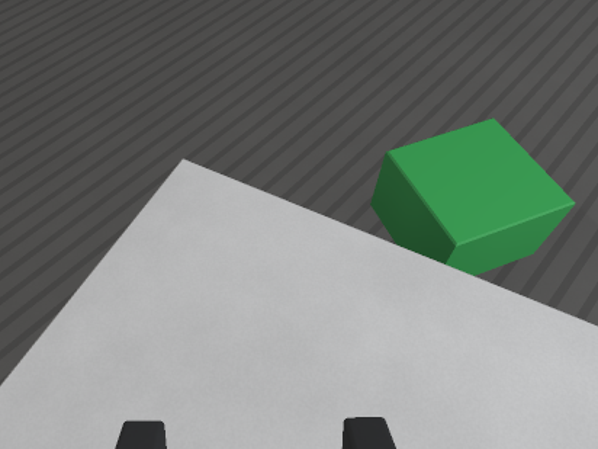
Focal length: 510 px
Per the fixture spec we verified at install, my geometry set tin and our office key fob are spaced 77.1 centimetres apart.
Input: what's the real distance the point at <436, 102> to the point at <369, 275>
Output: Estimated: 16.9 centimetres.
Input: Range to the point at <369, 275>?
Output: It's roughly 16.4 centimetres from the lens.
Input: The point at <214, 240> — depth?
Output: I'd say 16.7 centimetres.
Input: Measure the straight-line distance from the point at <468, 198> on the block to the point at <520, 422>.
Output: Just about 9.2 centimetres.
